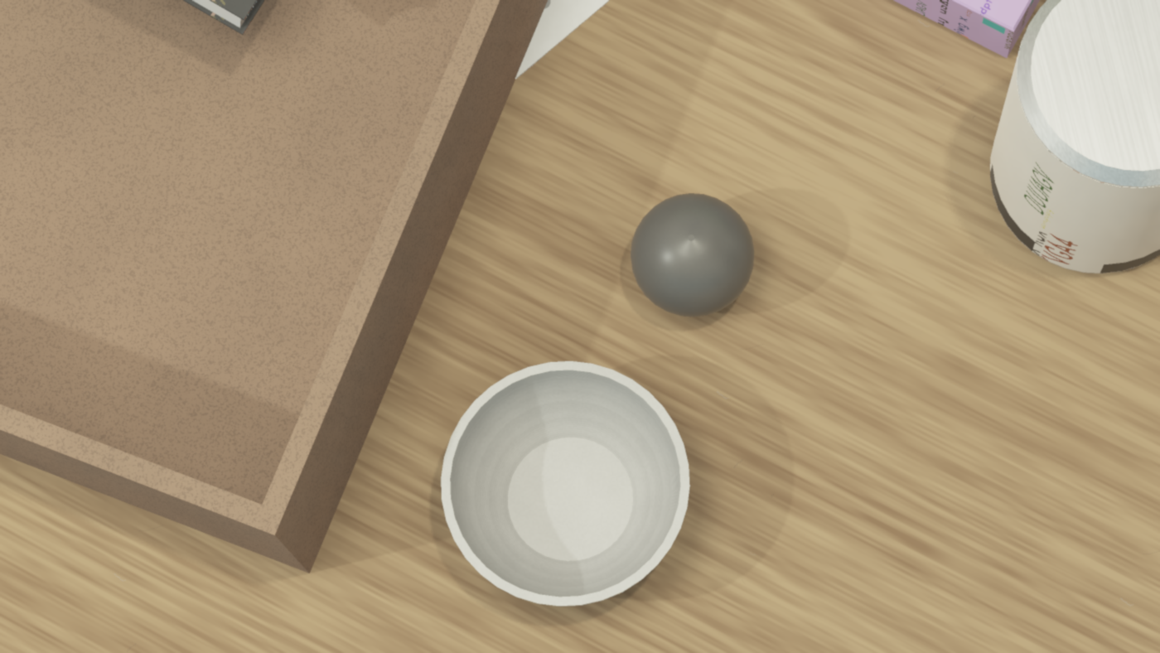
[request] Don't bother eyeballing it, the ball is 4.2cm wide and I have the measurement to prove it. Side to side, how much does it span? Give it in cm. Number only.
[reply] 4.2
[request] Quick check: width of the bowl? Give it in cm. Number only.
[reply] 8.3
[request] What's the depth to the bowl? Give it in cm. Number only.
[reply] 97.6
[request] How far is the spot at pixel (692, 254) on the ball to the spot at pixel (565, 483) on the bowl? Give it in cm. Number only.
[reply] 9.2
